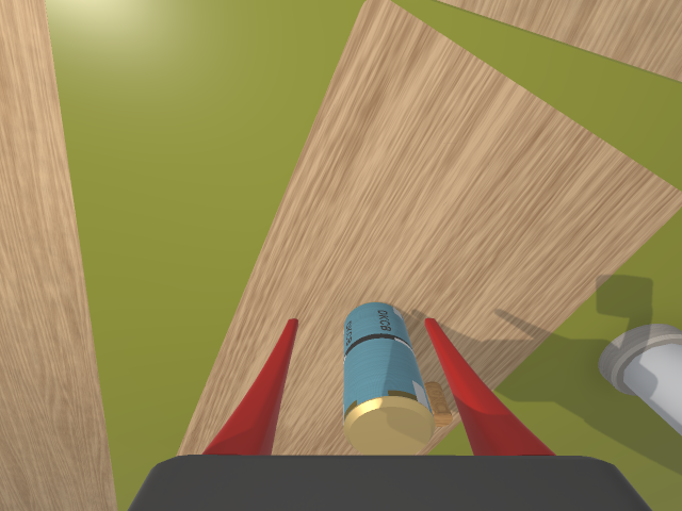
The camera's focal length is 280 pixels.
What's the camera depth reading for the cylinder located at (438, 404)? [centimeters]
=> 31.4cm
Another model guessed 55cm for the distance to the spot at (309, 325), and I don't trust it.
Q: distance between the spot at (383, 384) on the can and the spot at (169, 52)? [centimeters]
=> 29cm
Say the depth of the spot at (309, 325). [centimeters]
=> 31cm
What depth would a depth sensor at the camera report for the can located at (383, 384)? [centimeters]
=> 19.6cm
